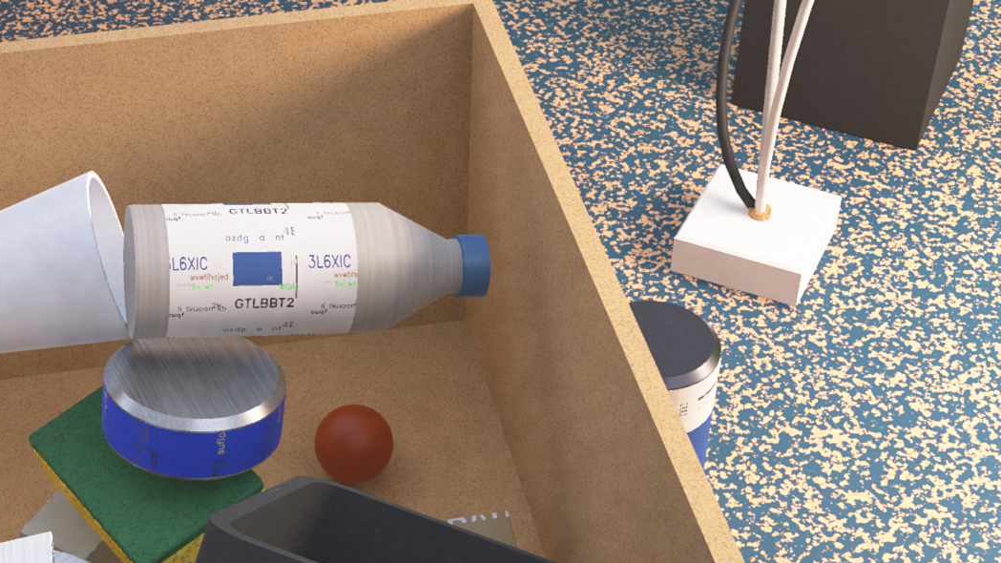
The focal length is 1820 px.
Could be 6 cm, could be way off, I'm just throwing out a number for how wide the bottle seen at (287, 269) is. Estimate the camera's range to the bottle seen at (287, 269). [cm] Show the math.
Real span ≈ 6.0 cm
Opposite edges: (306, 203), (307, 334)
Span in the image = √((307 - 306)² + (334 - 203)²) = 131 px
Depth = focal length · real span / span in the image = 1820 · 6.0 / 131 = 83.4 cm
